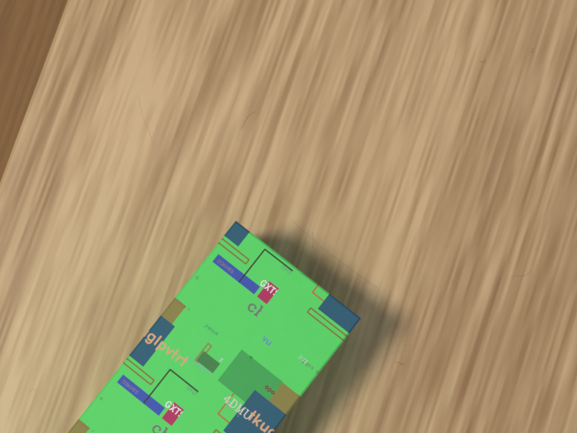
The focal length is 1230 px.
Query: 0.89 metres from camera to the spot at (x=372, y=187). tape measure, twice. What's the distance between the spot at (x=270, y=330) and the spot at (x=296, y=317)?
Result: 0.02 metres
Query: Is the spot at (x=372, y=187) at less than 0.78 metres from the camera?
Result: no
